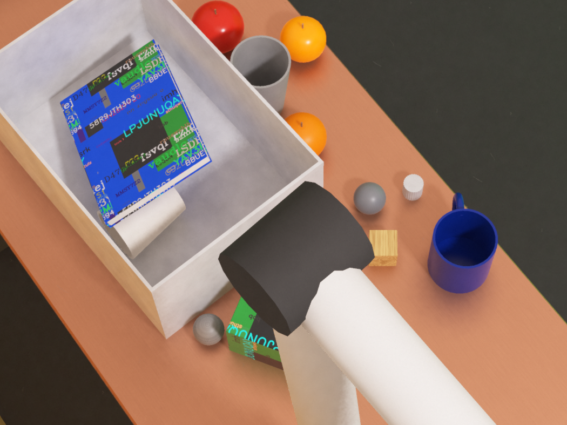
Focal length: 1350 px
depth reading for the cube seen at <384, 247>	6 ft.
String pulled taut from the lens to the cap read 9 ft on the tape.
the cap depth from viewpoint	9 ft.
